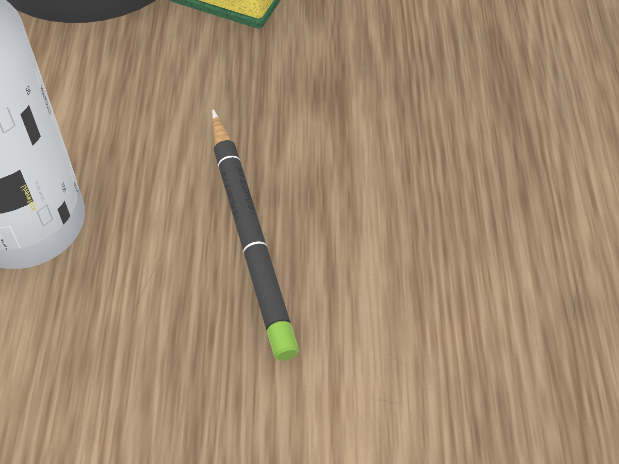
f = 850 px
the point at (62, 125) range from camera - 41 cm
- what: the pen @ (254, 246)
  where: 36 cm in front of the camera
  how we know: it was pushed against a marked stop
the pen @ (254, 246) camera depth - 36 cm
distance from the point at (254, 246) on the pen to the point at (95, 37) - 16.3 cm
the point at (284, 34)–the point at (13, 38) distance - 18.7 cm
